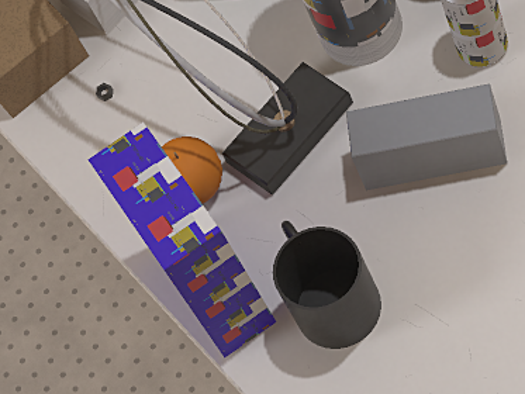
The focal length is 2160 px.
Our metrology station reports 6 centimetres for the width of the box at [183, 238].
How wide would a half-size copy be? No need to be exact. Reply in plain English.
Going by the figure you gave, it's 3 centimetres.
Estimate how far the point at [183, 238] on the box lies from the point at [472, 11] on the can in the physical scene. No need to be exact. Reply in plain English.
Between the point at [472, 11] on the can and the point at [183, 238] on the box, the distance is 38 centimetres.
